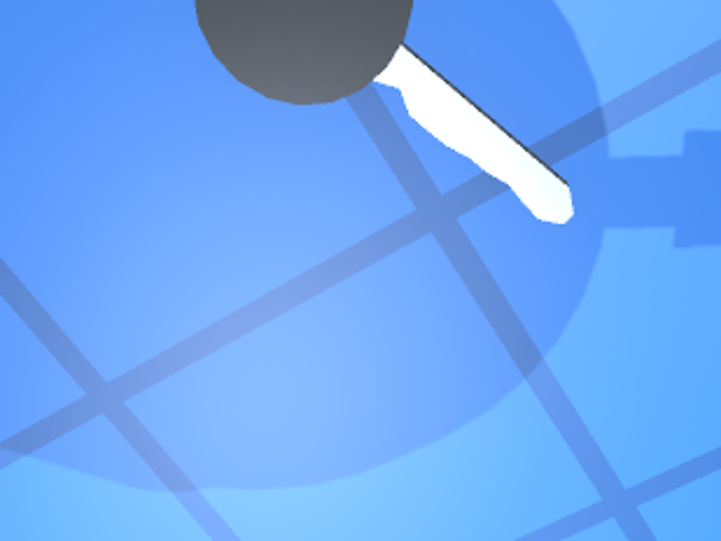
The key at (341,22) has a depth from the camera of 14 cm.
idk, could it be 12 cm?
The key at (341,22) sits 14 cm from the camera.
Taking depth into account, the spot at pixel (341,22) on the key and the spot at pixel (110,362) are 6 cm apart.
